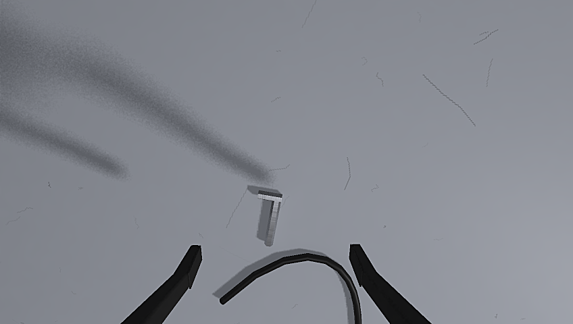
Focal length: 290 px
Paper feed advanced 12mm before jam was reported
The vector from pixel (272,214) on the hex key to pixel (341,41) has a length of 121mm.
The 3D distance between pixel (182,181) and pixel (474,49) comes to 204mm.
